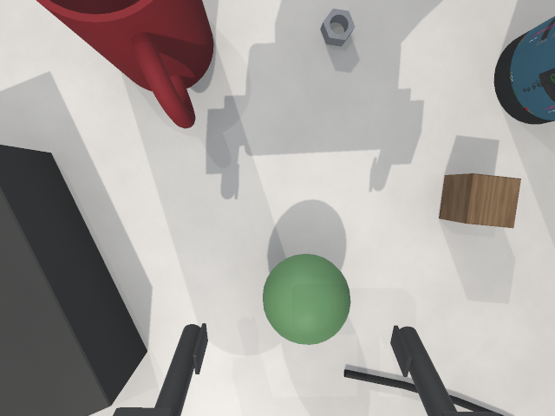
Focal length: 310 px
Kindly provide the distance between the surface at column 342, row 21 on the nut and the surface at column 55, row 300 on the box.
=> 24.7 cm
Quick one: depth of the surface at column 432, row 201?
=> 23.3 cm
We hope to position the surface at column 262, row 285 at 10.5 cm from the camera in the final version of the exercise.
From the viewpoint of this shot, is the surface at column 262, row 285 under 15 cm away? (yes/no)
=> No
